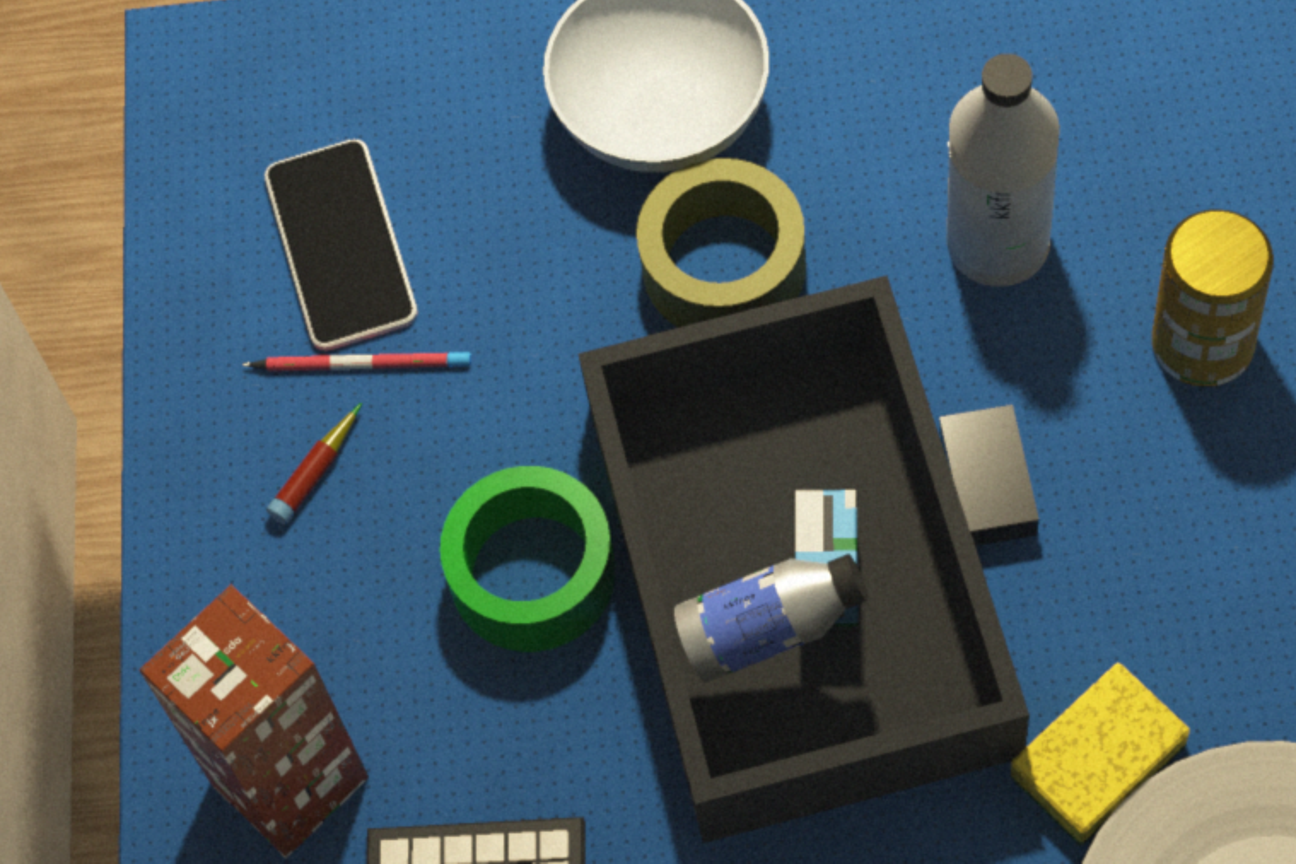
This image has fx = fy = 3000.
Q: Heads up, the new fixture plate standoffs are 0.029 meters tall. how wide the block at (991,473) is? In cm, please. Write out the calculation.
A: Distance ≈ 186.8 cm
Endpoints: (954, 484), (1026, 467)
Apparent size = √((1026 − 954)² + (484 − 467)²) = 74 px
Physical size = distance × apparent size ÷ focal length = 186.8 × 74 ÷ 3000 = 4.6 cm
